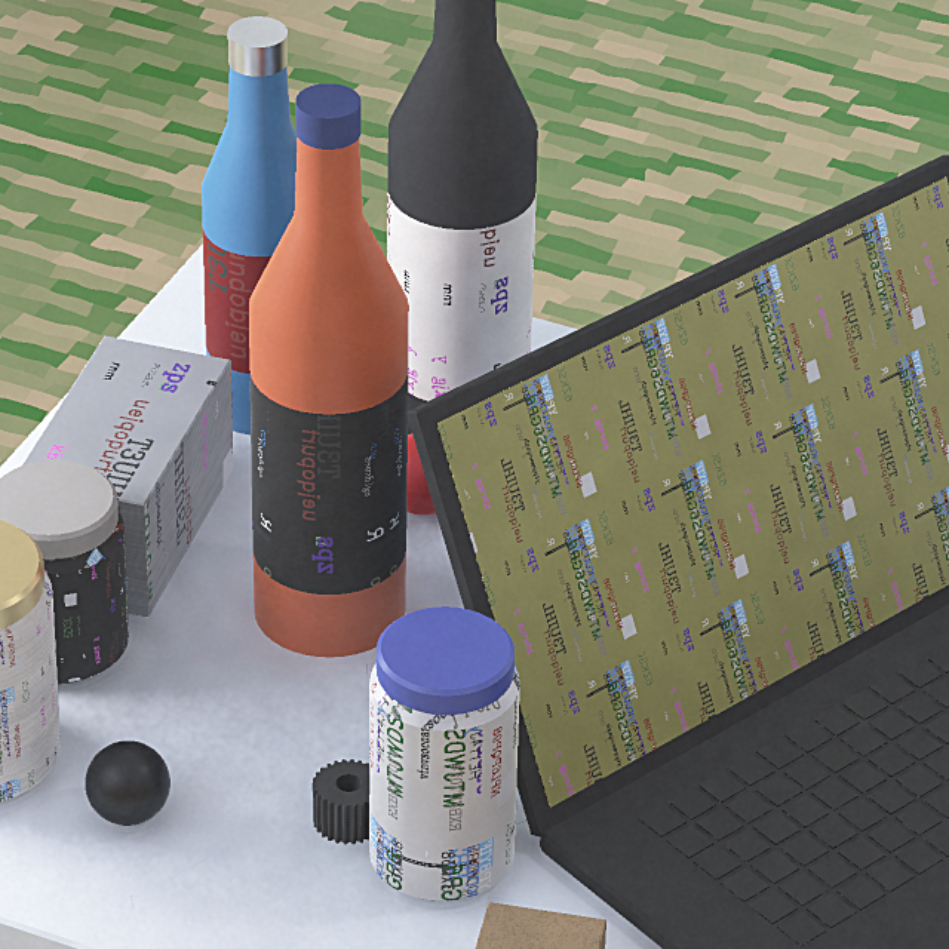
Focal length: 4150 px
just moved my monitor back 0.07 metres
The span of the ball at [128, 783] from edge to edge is 0.04 metres.
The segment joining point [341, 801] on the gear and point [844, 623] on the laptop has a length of 0.28 metres.
